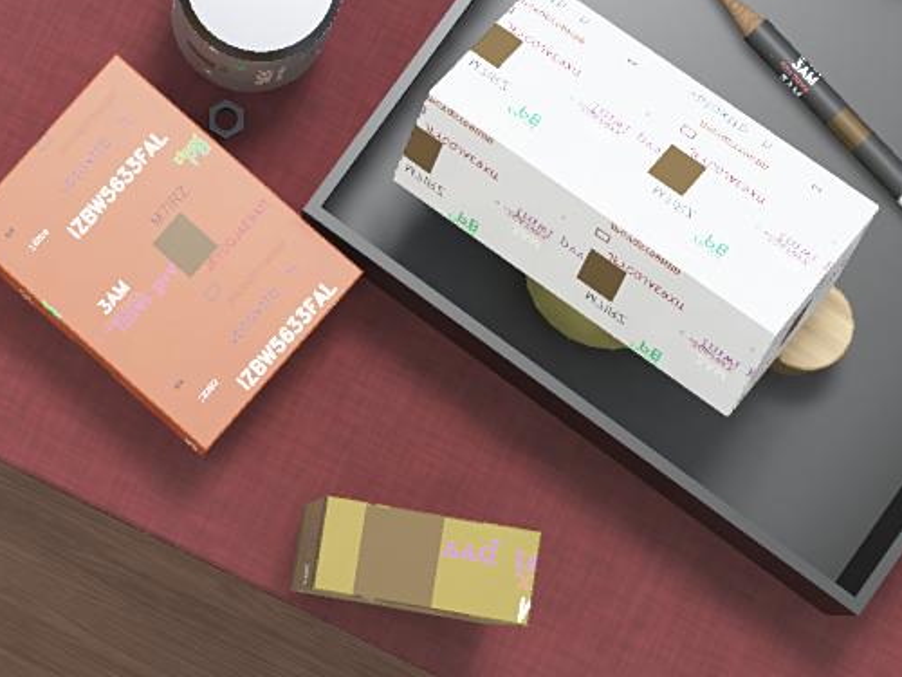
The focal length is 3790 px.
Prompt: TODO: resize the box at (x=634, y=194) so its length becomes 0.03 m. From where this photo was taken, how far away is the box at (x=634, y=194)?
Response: about 1.6 m

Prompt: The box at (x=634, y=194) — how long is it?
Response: about 0.18 m

